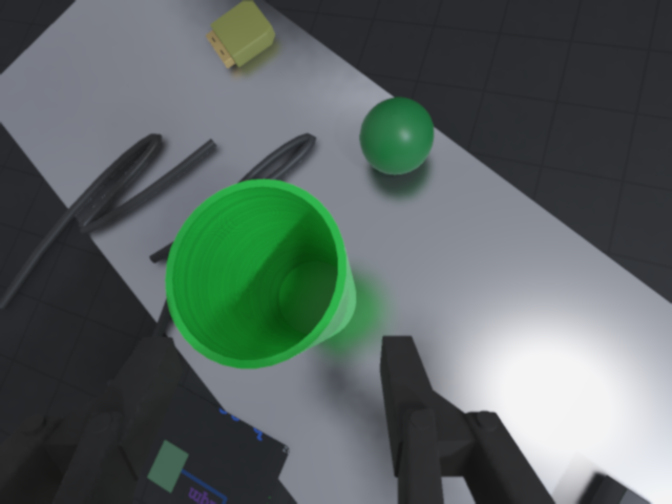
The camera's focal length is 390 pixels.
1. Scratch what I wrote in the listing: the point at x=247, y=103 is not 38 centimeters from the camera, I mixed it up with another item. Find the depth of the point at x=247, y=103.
About 27.8 centimeters.
